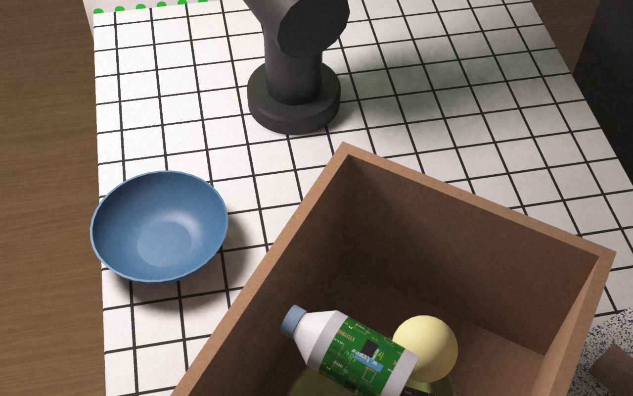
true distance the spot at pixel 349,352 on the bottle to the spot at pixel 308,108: 0.503 metres
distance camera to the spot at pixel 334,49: 1.266 metres
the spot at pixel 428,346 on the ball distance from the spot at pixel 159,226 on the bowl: 0.436 metres
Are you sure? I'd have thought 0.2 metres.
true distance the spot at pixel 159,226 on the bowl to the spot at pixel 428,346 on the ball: 0.436 metres
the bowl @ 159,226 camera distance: 1.045 metres
